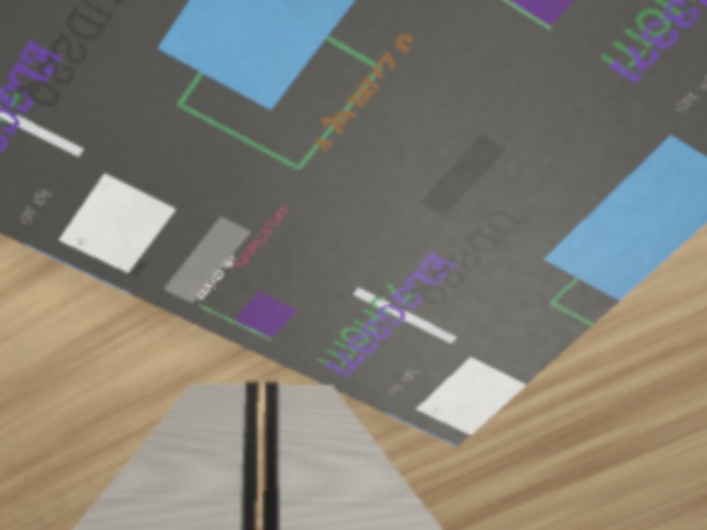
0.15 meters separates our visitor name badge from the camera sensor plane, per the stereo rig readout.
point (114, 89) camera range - 0.24 meters
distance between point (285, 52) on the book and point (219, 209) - 0.042 meters
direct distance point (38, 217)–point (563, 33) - 0.119 meters
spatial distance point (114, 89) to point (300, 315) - 0.074 meters
